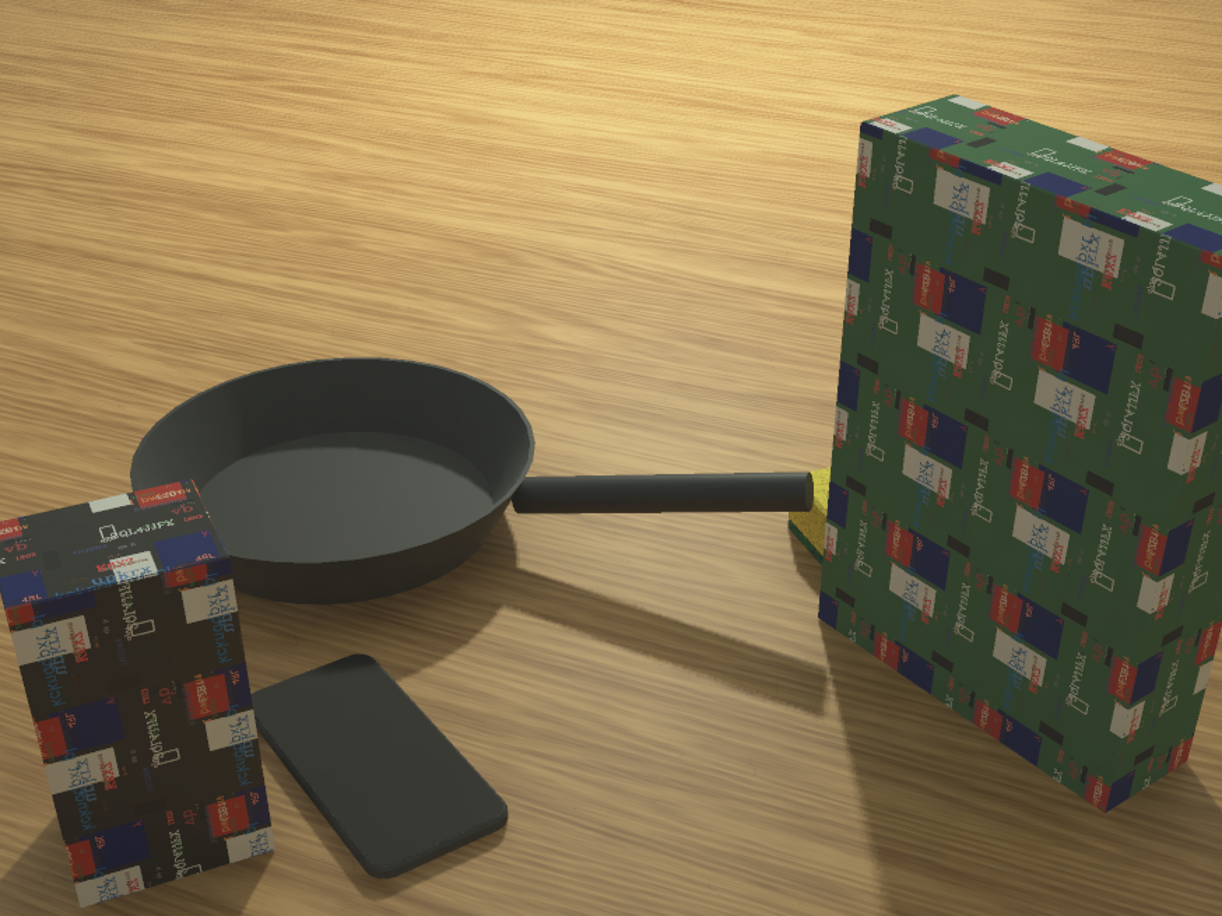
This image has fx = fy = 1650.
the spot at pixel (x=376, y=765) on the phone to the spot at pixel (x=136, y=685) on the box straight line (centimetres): 15.2
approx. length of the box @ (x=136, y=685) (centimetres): 17.7
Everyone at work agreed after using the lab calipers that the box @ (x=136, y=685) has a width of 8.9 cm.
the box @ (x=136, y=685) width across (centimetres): 8.9
